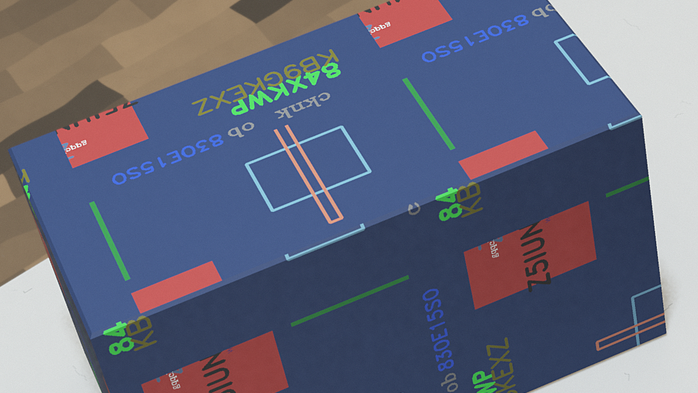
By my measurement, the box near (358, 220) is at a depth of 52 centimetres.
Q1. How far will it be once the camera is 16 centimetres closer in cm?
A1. 36 centimetres

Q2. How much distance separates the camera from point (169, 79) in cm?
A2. 199.3 centimetres

